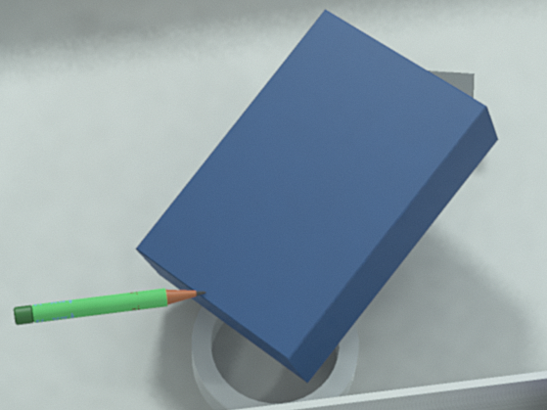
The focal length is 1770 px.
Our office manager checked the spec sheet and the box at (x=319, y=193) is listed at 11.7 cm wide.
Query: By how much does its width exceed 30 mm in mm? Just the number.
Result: 87
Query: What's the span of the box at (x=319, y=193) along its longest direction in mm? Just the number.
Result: 171
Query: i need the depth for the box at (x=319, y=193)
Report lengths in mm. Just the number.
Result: 935
